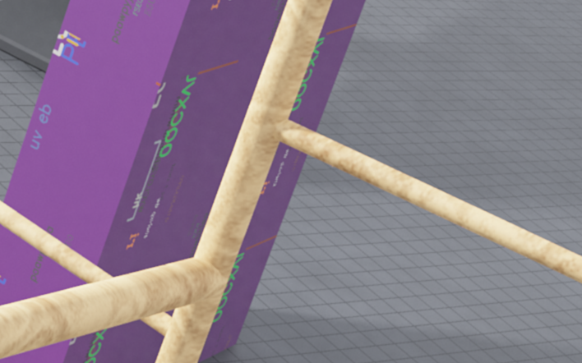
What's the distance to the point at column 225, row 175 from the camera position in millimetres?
654
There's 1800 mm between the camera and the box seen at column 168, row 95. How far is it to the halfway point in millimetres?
900
